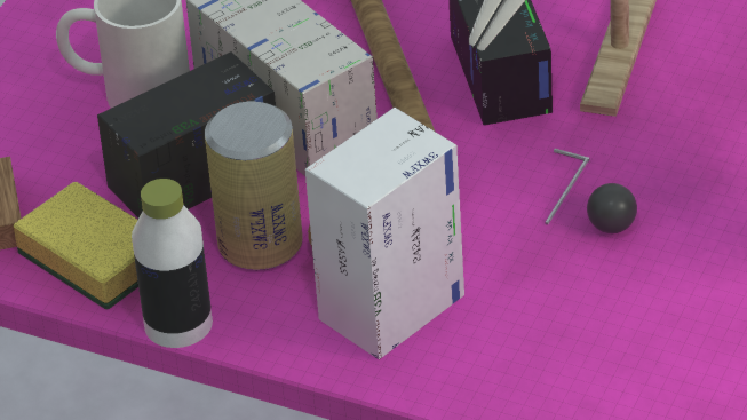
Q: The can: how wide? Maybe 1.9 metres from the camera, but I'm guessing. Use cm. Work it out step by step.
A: Distance from the camera: about 237.2 cm
Edges: (212, 190), (296, 181)
Span in the image = sqrt((296 - 212)^2 + (190 - 181)^2) = 84 px
Focal length: about 3130 px
True span = distance from the camera * span in the image / focal length = 237.2 * 84 / 3130 = 6.4 cm
